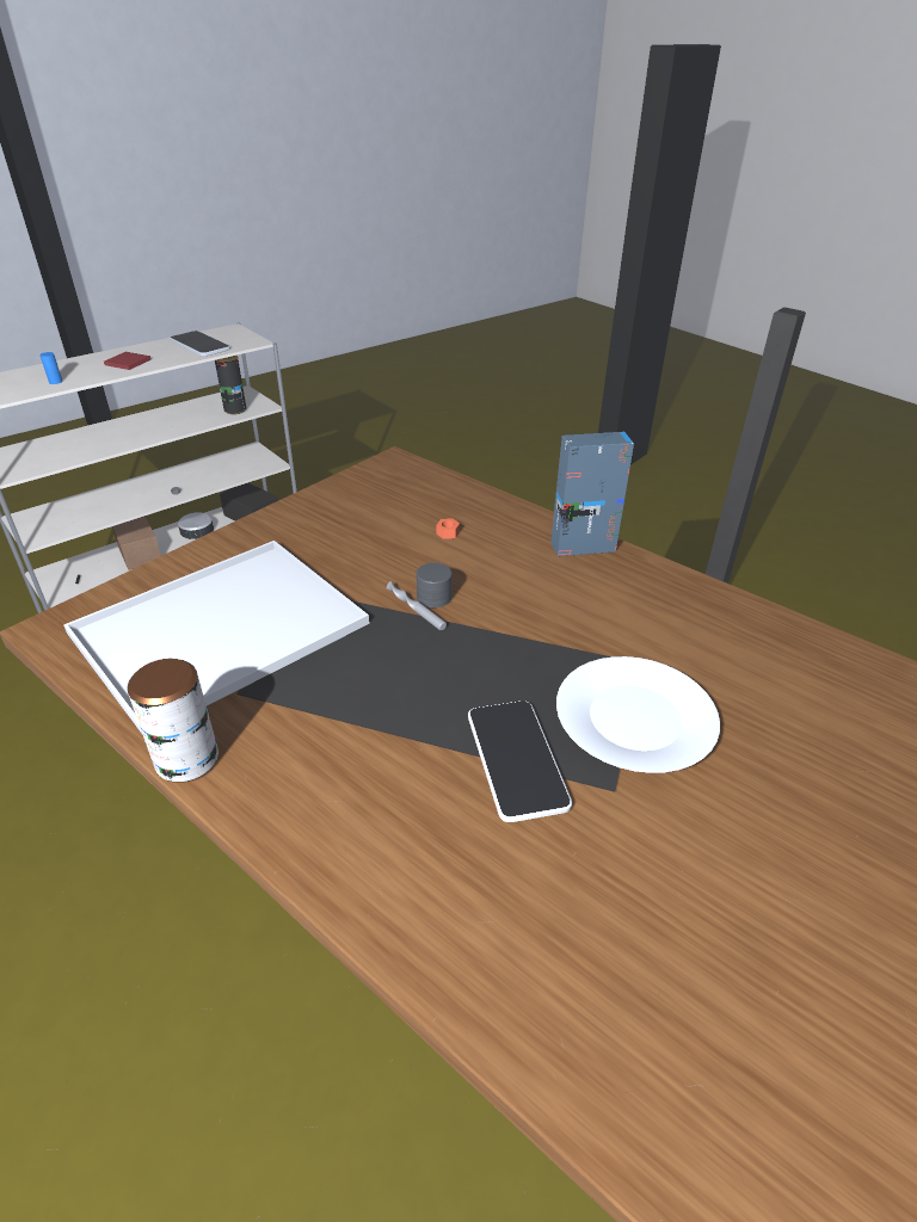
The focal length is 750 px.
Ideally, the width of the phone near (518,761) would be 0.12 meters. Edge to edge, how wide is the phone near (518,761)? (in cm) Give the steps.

Distance from the camera: about 80.6 cm
Edge pixels: (485, 771), (549, 750)
Apparent span = sqrt((549 - 485)^2 + (771 - 750)^2) = 67 px
Physical span = distance from the camera * apparent span / focal length = 80.6 * 67 / 750 = 7.2 cm
